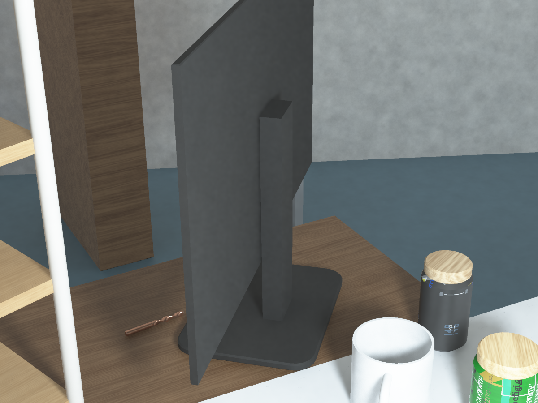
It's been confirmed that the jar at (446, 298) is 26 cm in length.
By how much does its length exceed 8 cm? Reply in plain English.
That comes to 18 cm.
